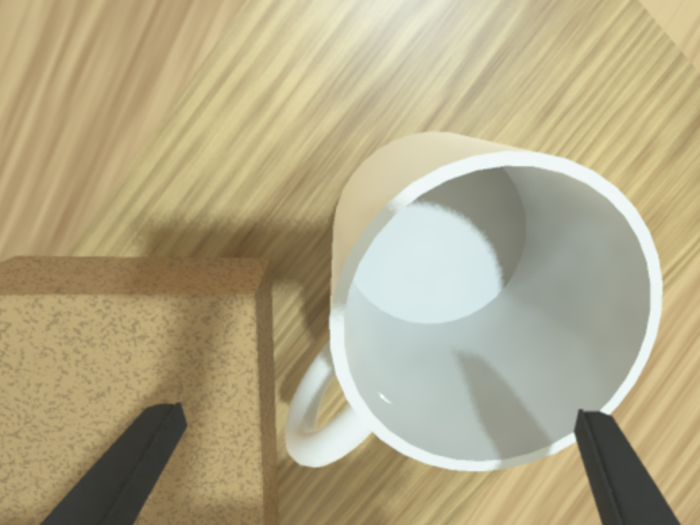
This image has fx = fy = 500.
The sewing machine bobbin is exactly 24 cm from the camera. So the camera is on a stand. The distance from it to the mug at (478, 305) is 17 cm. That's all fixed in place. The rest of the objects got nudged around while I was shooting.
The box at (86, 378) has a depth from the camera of 14 cm.
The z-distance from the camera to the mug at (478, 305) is 17 cm.
